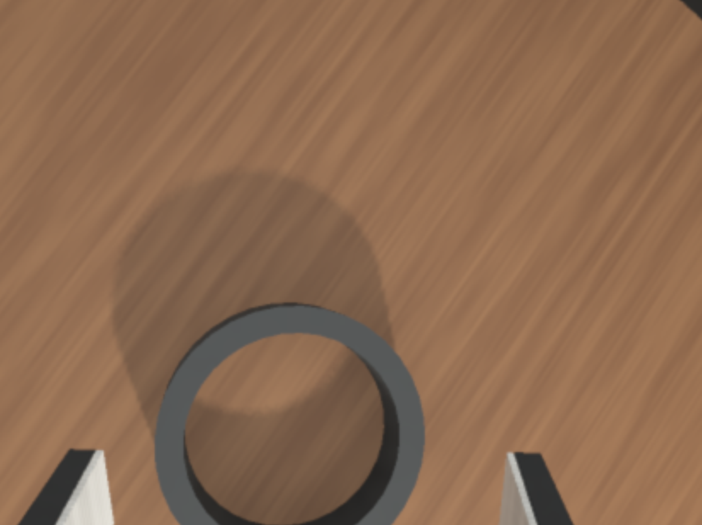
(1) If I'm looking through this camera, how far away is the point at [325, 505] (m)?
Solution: 0.284 m.
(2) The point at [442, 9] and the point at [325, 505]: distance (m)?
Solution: 0.199 m.
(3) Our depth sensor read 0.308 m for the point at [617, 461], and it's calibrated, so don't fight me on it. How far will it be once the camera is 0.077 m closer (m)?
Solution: 0.231 m.
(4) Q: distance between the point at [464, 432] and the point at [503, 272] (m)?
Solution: 0.066 m.
